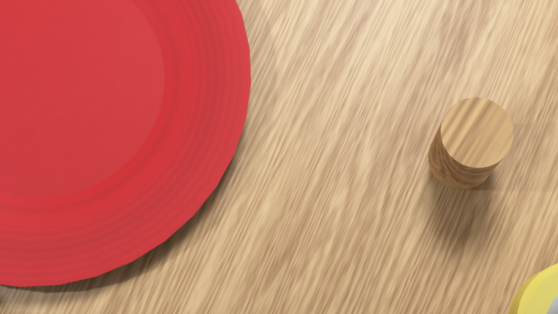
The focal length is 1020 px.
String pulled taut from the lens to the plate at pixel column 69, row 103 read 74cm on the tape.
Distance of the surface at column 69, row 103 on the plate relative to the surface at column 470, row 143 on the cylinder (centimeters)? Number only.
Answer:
28.9
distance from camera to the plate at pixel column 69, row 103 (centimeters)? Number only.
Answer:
74
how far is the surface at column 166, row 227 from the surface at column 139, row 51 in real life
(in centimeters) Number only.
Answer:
13.4
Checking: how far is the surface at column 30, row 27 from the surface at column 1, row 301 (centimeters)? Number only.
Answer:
20
